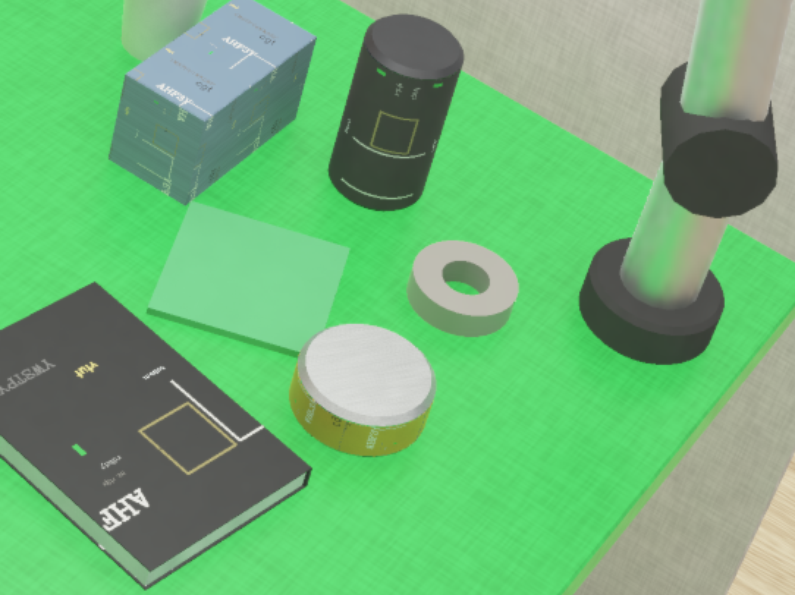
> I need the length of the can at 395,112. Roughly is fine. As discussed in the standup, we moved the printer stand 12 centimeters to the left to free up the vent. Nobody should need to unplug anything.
13 centimeters.
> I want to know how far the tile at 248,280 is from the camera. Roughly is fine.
153 centimeters.
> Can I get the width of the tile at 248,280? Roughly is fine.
11 centimeters.
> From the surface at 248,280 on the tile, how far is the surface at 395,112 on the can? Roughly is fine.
14 centimeters.
